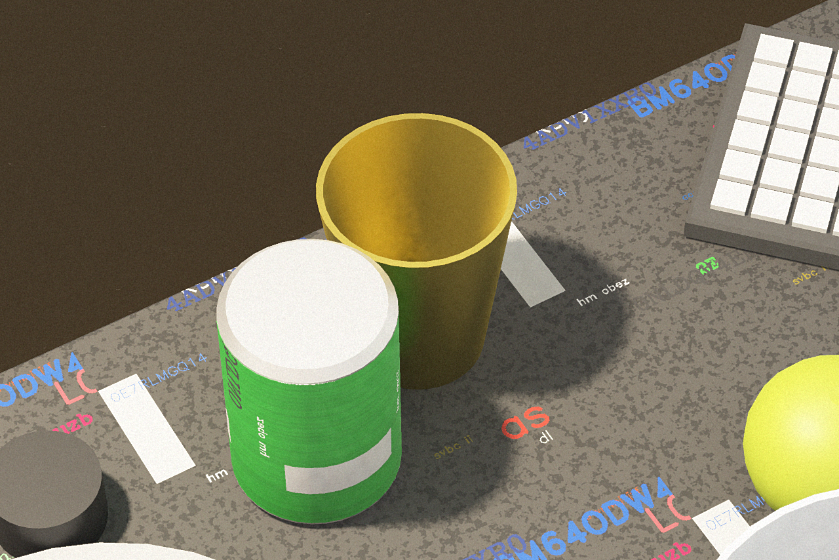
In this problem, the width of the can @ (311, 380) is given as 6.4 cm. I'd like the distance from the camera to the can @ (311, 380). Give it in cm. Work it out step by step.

Physical span ≈ 6.4 cm (your figure)
Edge pixels: (224, 385), (399, 377)
Span in pixels = √((399 − 224)² + (385 − 377)²) = 175 px
Focal length ≈ 2830 px
Distance = focal length × physical span / span in pixels = 2830 × 6.4 / 175 = 103.5 cm
